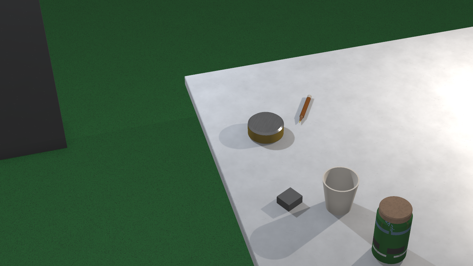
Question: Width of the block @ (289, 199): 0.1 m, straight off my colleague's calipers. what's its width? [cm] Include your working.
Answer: Real size = 10.0 cm (as stated)
Answer: 10.0 cm
